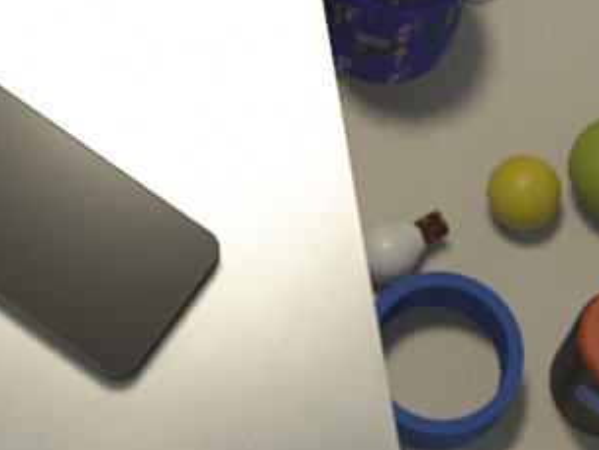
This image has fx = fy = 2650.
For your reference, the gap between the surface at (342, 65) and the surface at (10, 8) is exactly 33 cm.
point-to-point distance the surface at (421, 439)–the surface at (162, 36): 31.1 cm
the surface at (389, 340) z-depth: 109.8 cm
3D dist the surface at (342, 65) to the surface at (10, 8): 33 cm
